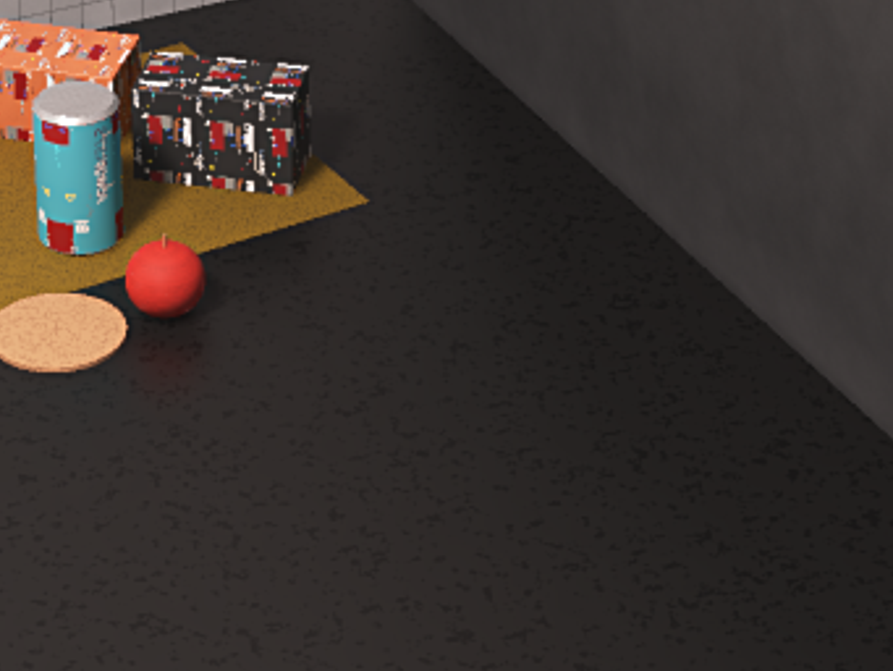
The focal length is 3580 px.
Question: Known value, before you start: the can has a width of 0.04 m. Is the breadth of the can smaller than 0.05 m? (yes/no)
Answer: Yes

